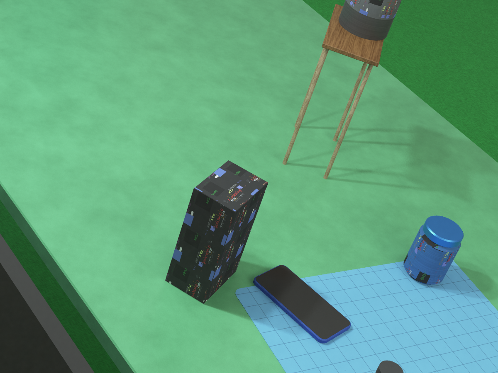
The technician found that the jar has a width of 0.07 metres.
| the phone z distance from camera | 1.47 metres. |
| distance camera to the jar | 1.56 metres. |
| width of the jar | 0.07 metres. |
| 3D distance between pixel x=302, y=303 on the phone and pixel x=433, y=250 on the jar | 0.25 metres. |
